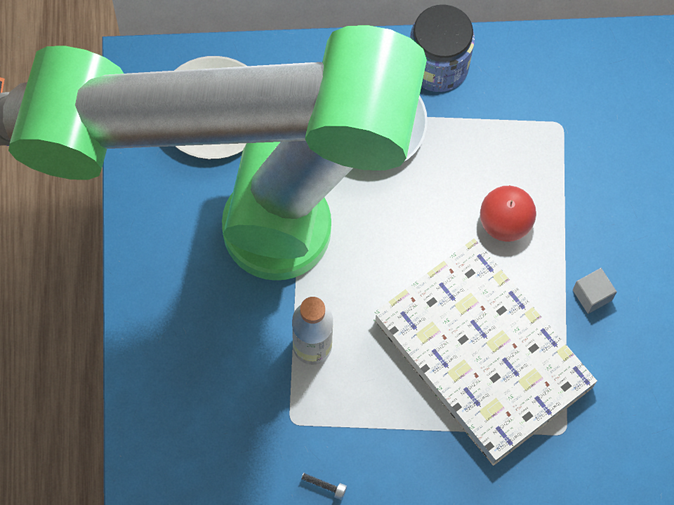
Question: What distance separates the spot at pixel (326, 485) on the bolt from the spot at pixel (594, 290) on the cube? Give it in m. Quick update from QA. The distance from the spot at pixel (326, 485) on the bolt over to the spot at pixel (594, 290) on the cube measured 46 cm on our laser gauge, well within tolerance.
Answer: 0.46

